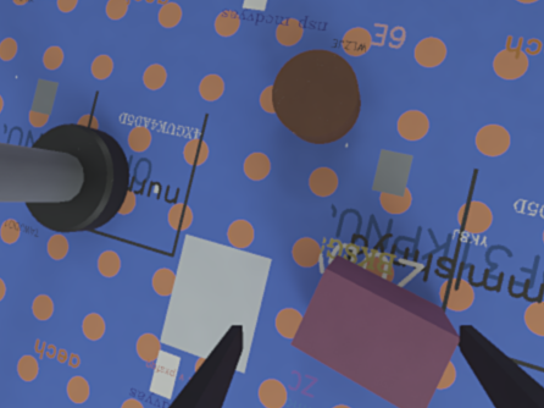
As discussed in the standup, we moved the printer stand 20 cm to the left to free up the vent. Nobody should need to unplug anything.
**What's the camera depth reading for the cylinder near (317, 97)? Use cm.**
21.2 cm

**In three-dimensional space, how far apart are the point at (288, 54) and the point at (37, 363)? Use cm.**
34.1 cm

